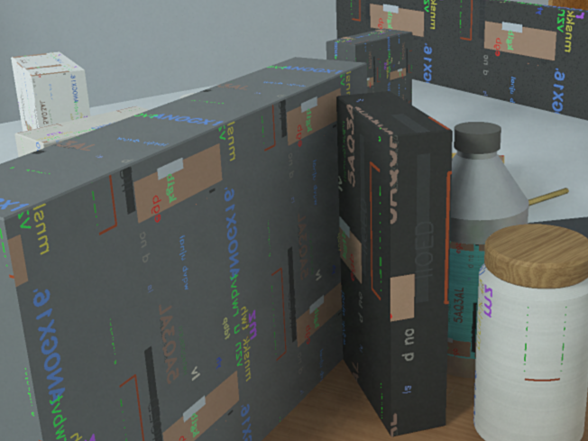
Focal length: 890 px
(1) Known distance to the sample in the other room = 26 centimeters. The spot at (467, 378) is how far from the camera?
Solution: 59 centimeters
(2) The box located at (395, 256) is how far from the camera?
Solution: 49 centimeters
